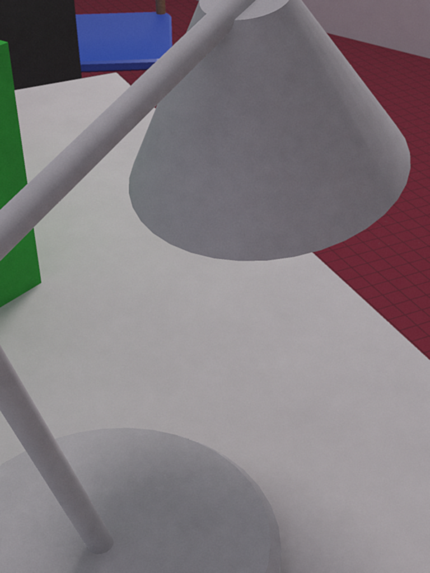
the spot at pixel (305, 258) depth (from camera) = 67.6 cm.
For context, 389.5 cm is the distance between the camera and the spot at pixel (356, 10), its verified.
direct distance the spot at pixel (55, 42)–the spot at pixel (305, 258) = 58.9 cm.
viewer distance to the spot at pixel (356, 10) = 389.5 cm.
